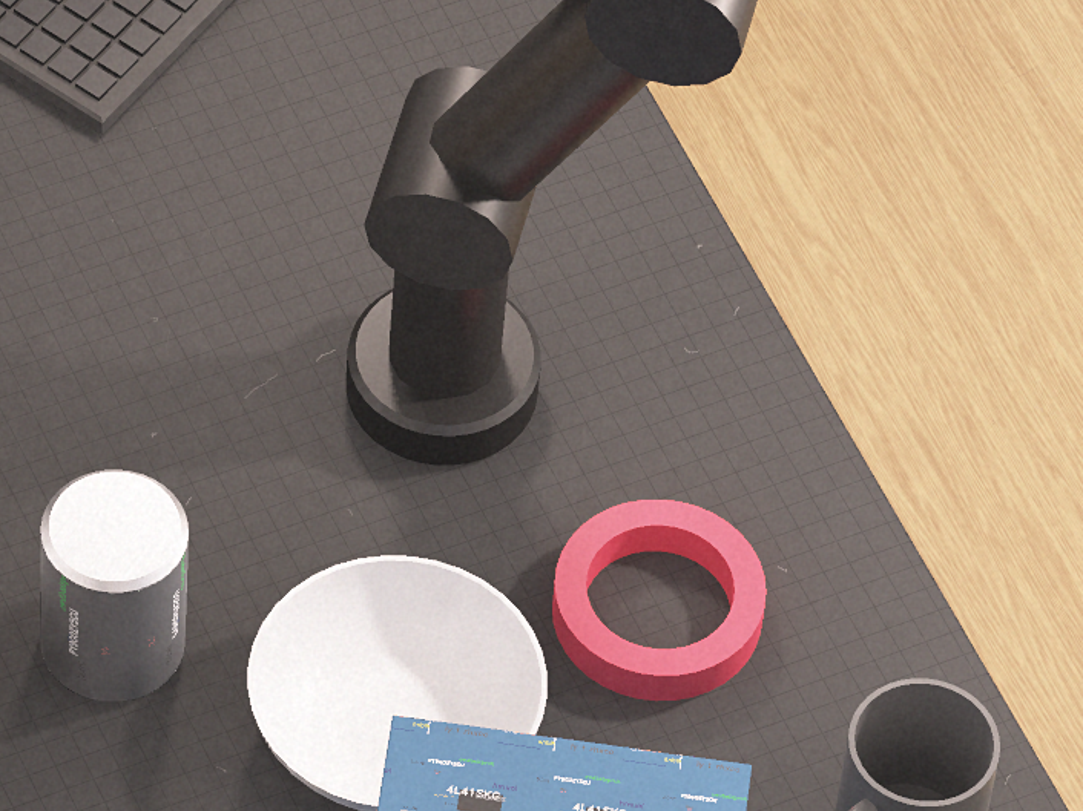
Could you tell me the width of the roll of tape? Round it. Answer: about 0.1 meters
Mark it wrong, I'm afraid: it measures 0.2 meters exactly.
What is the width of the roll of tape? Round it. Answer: 0.2 meters
